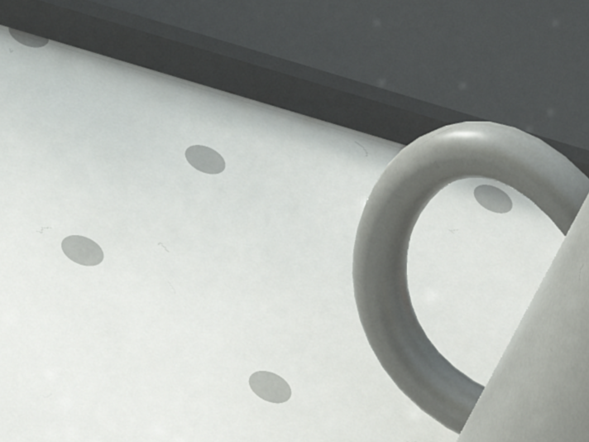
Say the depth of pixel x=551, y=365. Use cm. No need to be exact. It's roughly 70 cm from the lens.
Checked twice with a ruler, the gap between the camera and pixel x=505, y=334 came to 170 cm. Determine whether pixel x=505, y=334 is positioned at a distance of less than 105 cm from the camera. No.
